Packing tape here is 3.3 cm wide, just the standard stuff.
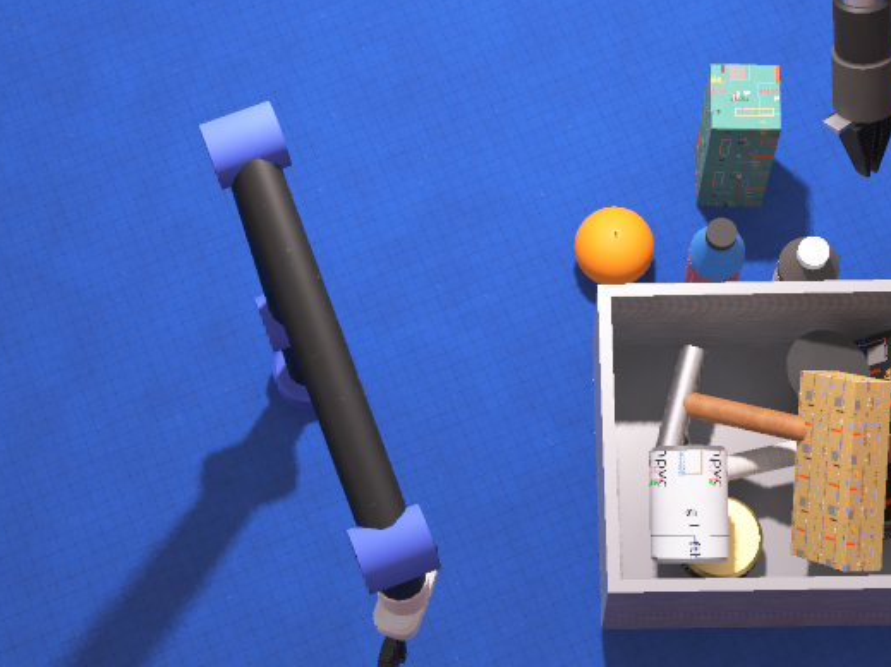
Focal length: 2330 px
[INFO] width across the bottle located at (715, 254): 5 cm
